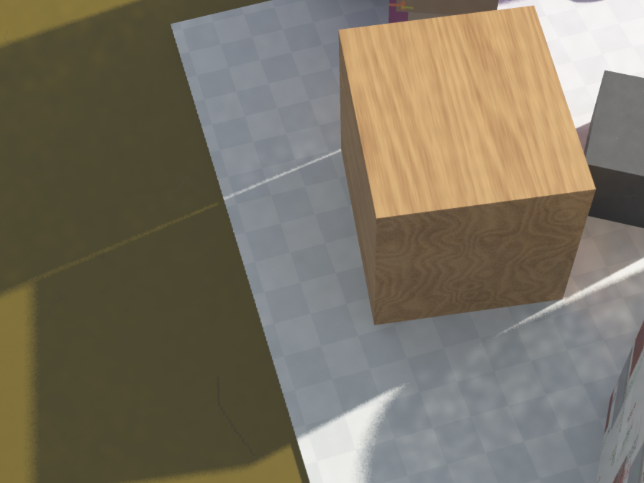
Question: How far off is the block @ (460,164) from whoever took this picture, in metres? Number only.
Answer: 0.33

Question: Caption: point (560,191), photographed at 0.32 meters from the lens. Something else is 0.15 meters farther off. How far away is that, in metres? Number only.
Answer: 0.47

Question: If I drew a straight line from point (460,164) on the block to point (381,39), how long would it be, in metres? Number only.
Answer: 0.05

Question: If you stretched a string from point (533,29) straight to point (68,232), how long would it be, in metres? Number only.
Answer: 0.17

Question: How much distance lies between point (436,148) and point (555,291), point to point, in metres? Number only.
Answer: 0.07

